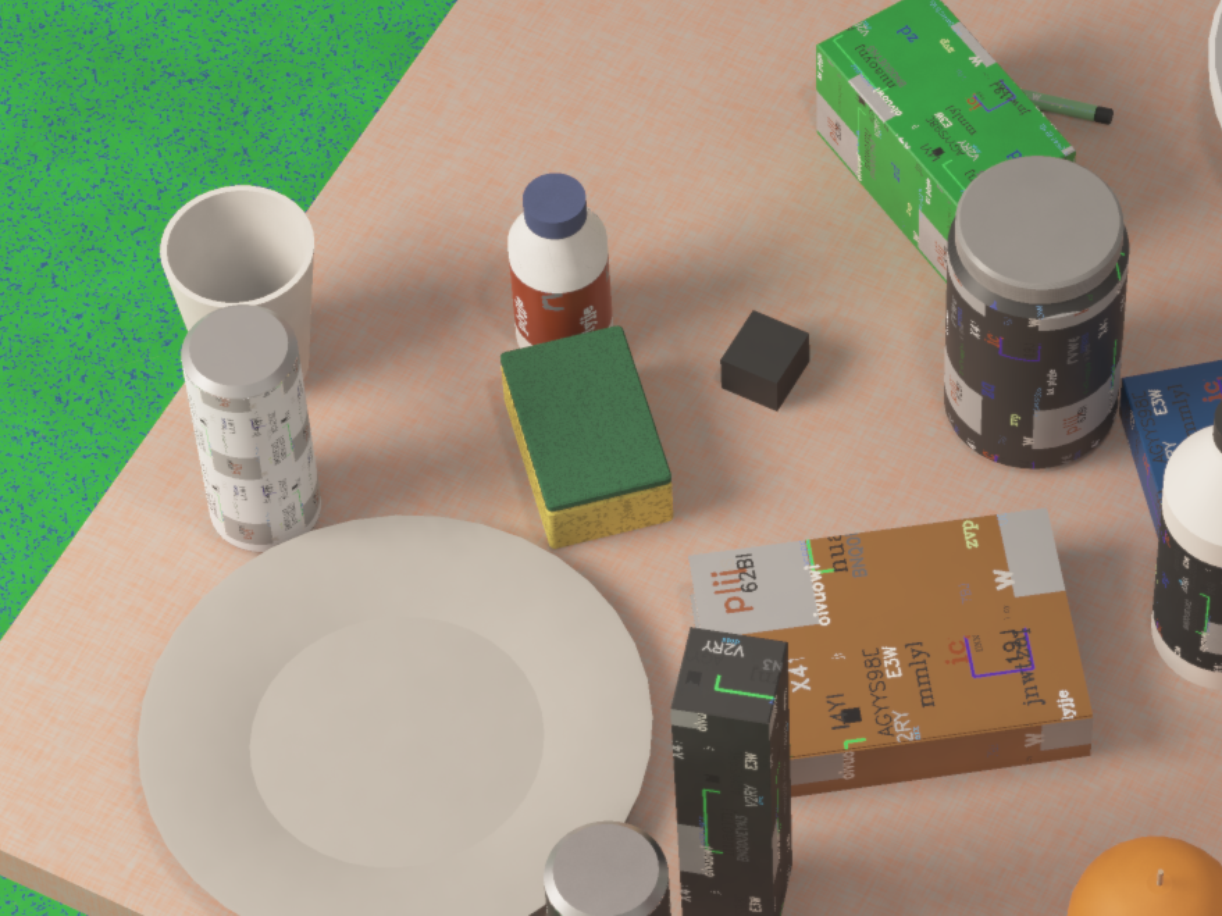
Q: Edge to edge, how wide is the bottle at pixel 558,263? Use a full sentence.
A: The bottle at pixel 558,263 has a width of 0.05 m.
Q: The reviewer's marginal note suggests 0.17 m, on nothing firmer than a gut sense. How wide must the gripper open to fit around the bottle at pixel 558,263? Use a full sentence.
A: For the bottle at pixel 558,263, the width is 0.05 m.
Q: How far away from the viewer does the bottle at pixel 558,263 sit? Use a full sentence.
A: The z-distance from the camera to the bottle at pixel 558,263 is 2.39 m.
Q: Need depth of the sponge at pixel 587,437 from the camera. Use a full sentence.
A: The camera depth at the sponge at pixel 587,437 is 2.38 m.
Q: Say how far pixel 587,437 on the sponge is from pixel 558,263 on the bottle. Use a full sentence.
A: The 3D distance between pixel 587,437 on the sponge and pixel 558,263 on the bottle comes to 0.08 m.
